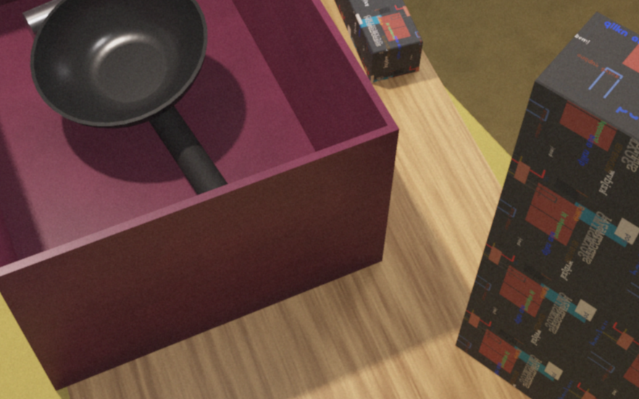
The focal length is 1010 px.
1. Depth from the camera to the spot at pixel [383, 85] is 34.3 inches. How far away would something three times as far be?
102.9 inches
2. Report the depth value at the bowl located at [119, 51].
about 33.2 inches
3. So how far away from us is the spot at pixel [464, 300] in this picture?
about 29.9 inches
